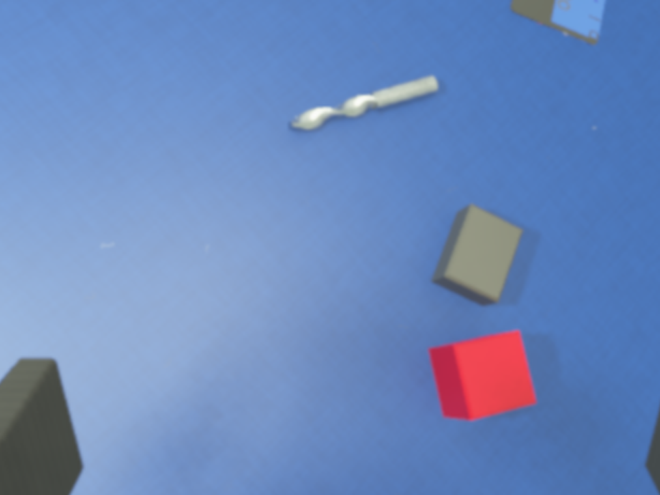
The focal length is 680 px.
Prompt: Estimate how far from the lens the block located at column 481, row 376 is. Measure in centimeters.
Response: 29 cm

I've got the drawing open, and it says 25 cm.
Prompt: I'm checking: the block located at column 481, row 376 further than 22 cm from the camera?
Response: Yep

